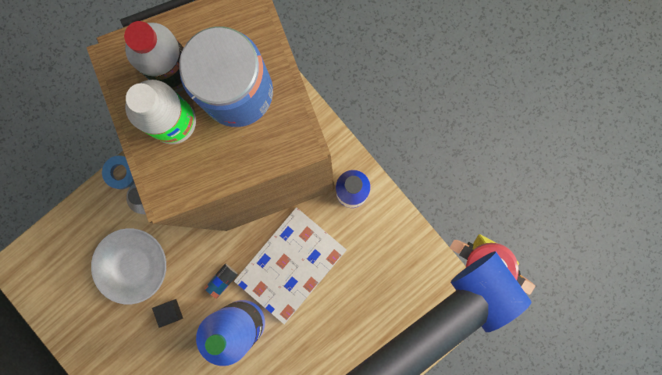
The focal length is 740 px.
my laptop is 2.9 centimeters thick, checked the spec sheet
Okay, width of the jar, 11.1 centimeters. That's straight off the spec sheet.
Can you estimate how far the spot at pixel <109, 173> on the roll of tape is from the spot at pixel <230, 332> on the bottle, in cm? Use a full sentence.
A straight line from the spot at pixel <230, 332> on the bottle to the spot at pixel <109, 173> on the roll of tape would be 60.5 centimeters long.
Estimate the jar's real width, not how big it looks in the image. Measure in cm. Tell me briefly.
The width of the jar is 11.1 centimeters.
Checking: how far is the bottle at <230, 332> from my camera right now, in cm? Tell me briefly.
The camera depth at the bottle at <230, 332> is 150.7 centimeters.
